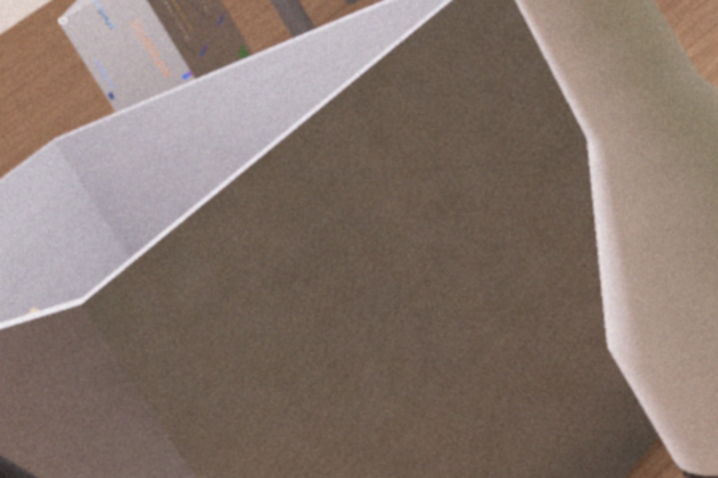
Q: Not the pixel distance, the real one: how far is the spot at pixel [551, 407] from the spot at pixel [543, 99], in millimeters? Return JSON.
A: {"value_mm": 141}
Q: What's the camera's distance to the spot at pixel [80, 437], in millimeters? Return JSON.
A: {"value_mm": 874}
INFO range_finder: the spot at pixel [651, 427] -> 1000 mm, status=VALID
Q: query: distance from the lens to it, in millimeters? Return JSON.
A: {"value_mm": 1000}
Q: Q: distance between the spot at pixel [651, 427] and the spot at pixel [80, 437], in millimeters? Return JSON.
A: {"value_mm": 277}
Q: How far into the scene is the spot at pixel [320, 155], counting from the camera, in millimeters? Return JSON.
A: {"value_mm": 905}
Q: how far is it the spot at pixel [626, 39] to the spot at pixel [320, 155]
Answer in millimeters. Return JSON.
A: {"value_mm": 379}
